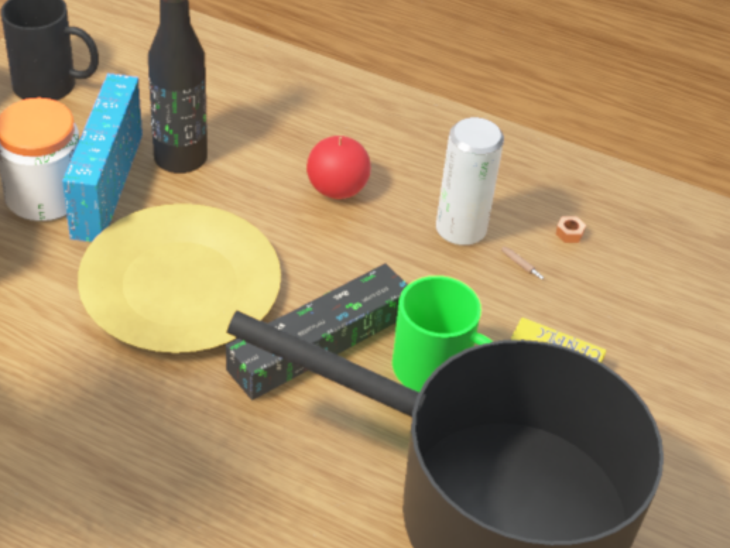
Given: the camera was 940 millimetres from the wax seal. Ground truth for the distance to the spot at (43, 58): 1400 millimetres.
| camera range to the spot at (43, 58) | 1400 millimetres |
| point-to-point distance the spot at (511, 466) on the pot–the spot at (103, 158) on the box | 490 millimetres |
